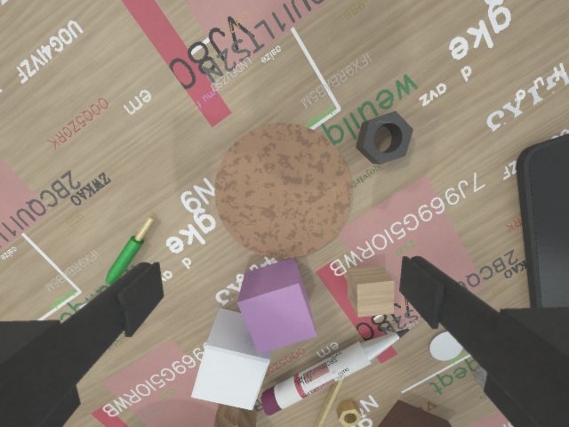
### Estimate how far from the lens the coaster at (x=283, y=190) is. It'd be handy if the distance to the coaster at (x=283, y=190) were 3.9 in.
6.2 in

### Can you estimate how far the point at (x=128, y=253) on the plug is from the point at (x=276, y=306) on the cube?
3.9 in

